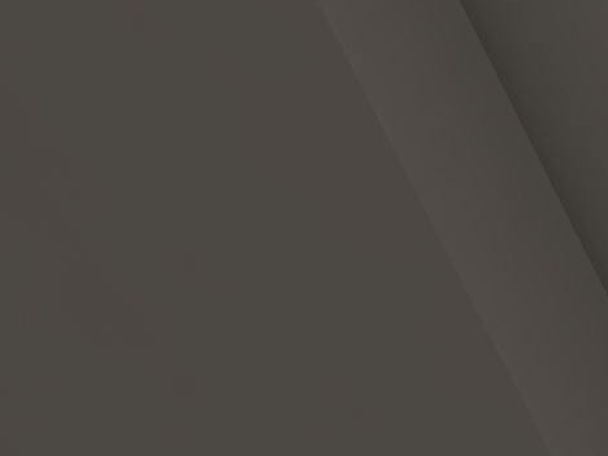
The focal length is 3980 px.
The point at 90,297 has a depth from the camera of 85.9cm.
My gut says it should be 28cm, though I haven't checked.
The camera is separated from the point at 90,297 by 85.9cm.
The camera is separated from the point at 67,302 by 87cm.
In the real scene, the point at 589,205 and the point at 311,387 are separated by 13.2cm, point to point.
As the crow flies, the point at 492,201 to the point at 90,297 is 19.4cm.
